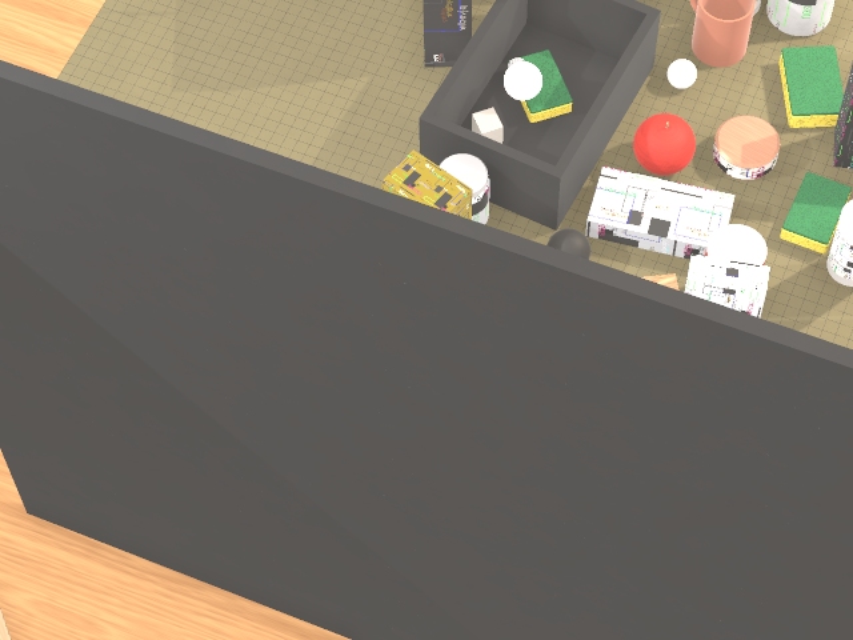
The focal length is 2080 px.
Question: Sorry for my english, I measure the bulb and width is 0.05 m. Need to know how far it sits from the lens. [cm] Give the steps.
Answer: True span ≈ 5.0 cm, as given
Endpoints: (506, 73), (540, 88)
Span in pixels = √((540 - 506)² + (88 - 73)²) = 37 px
Depth = focal length × true span / span in pixels = 2080 × 5.0 / 37 = 281.1 cm
